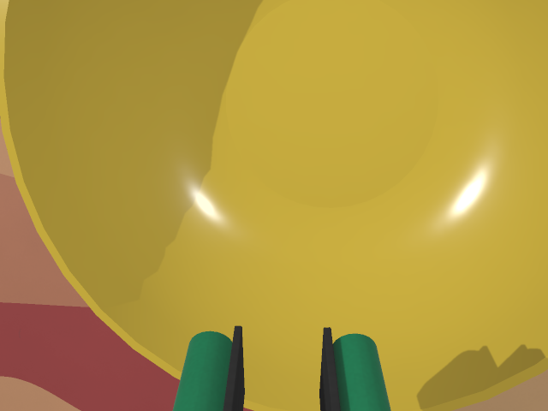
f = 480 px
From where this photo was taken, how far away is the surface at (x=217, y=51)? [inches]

7.1 in

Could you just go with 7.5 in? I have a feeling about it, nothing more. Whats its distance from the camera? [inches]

7.1 in

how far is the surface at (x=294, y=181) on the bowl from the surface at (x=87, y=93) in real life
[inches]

3.2 in

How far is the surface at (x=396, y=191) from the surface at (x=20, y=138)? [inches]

5.1 in

